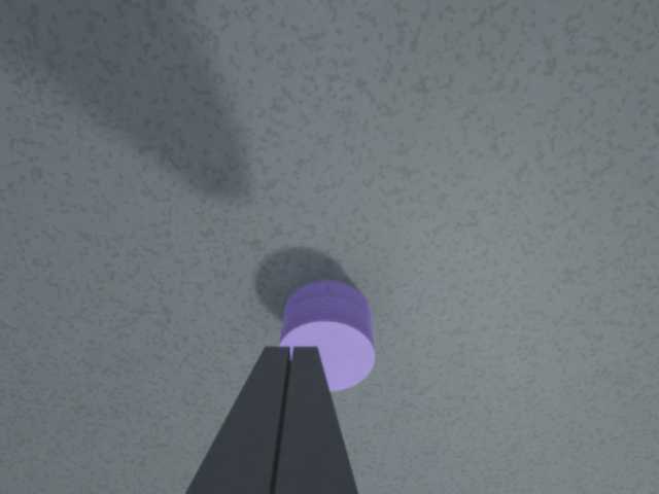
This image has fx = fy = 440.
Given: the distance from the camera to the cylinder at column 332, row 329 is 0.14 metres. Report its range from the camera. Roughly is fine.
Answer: That's 0.14 metres.
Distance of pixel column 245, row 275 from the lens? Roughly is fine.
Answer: 0.16 metres from the camera.
